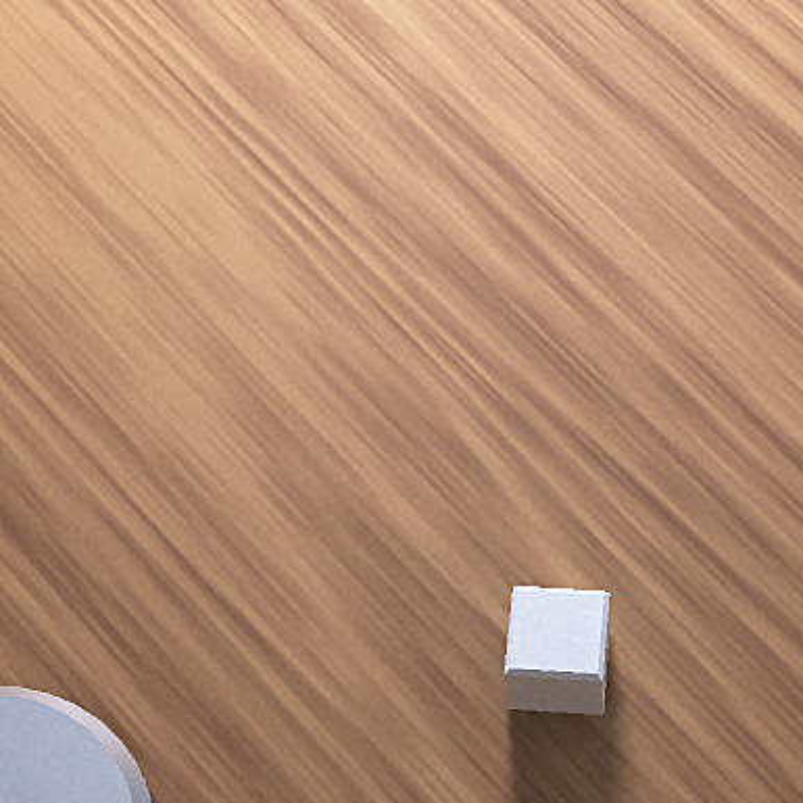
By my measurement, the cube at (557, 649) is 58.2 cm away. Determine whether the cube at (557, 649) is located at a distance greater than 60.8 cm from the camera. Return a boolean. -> false
